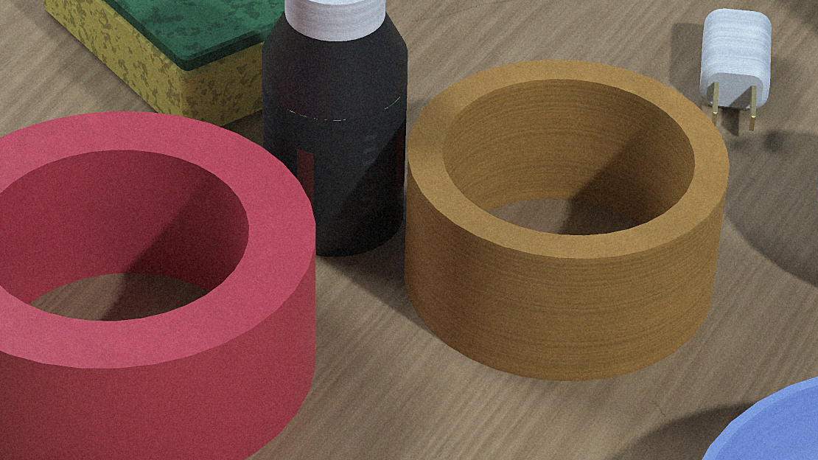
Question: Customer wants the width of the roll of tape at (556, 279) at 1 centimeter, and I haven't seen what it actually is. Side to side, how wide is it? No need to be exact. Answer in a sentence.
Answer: My estimate is 9 centimeters.

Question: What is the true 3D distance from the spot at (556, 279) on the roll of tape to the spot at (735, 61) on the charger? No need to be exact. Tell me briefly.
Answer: roughly 16 centimeters

